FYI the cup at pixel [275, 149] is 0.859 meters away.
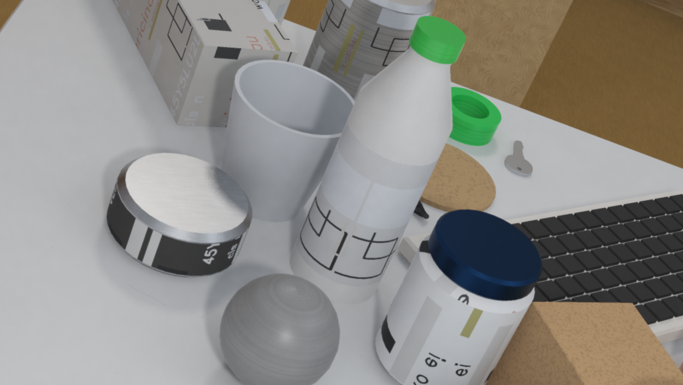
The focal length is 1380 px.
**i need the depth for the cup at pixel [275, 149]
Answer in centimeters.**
Depth: 85.9 cm.

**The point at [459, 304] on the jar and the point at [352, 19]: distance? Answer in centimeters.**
Straight line: 28.8 cm.

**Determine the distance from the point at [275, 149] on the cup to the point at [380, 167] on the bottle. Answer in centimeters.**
It comes to 8.6 cm.

